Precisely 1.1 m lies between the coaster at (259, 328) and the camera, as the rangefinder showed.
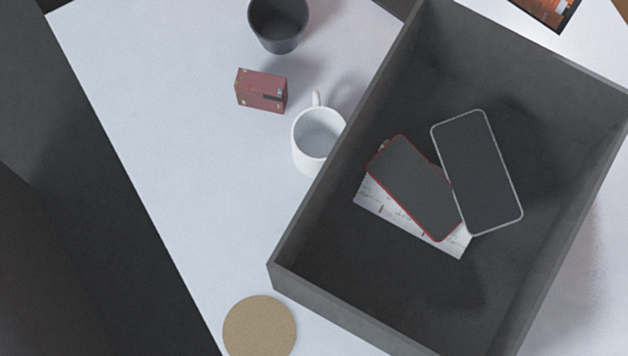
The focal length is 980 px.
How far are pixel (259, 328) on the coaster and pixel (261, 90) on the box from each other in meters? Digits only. 0.27
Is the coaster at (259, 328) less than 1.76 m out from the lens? yes
